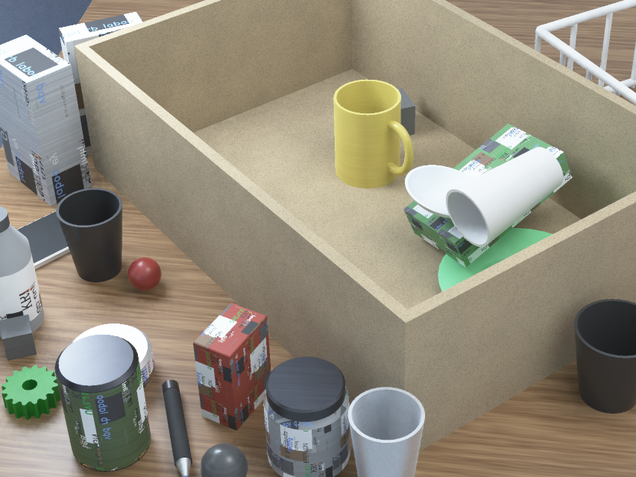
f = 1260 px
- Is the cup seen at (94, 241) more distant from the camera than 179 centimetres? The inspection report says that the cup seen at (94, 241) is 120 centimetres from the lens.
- no
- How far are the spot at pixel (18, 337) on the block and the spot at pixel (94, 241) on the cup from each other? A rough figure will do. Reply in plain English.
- 12 centimetres
